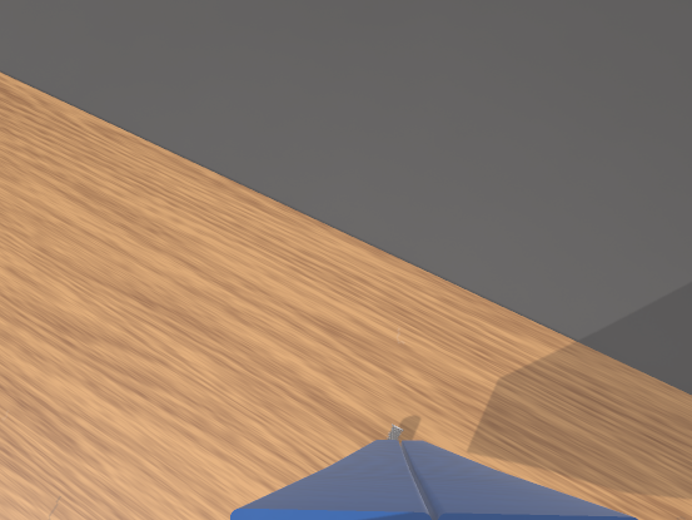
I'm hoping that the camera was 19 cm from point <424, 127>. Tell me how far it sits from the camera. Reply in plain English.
The depth is 17.8 cm.
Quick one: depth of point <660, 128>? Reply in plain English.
Close to 16.6 cm.
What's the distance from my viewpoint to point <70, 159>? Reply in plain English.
About 19.2 cm from the camera.
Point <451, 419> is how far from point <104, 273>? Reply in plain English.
I'd say 13.3 cm.
